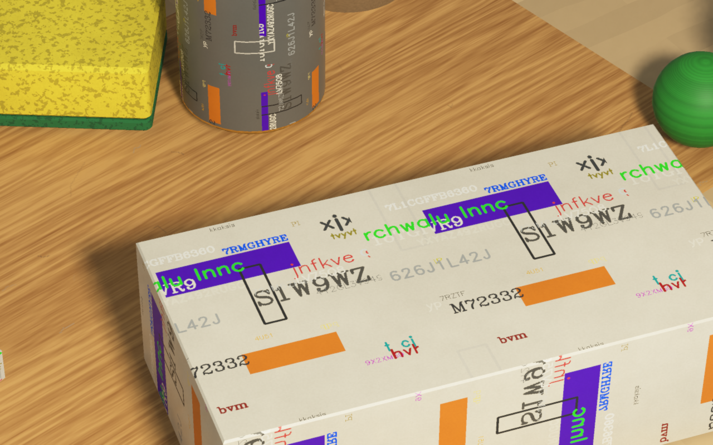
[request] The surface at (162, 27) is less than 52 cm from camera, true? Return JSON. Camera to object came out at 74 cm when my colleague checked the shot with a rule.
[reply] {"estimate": false}
